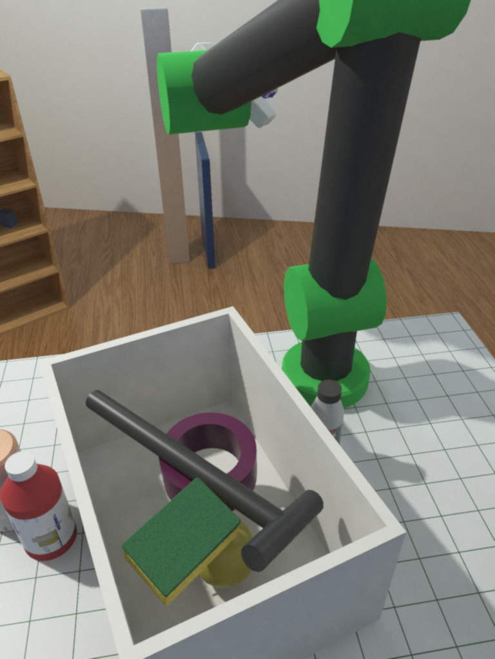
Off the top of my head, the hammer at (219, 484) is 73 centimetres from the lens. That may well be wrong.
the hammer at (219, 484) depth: 57.4 centimetres
